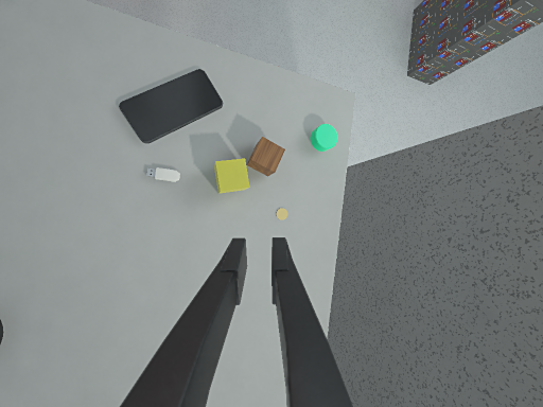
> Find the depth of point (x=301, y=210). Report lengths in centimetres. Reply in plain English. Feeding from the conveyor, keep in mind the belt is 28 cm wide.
The camera sees point (x=301, y=210) at a depth of 43 cm.
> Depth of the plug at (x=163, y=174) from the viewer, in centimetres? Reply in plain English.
Seen from the camera, the plug at (x=163, y=174) lies at a depth of 36 cm.
